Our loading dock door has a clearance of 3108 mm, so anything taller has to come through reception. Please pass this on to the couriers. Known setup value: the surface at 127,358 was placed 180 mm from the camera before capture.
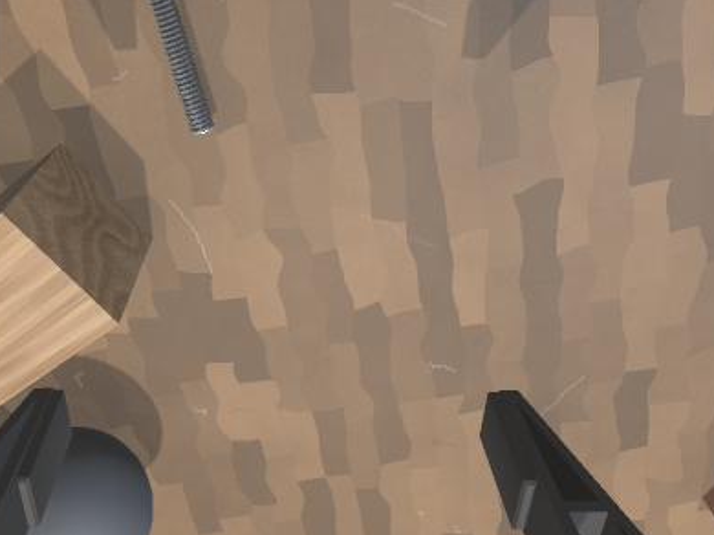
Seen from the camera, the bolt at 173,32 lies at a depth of 131 mm.
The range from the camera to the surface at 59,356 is 134 mm.
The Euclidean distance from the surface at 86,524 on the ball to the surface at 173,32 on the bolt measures 115 mm.
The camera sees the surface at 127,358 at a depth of 180 mm.
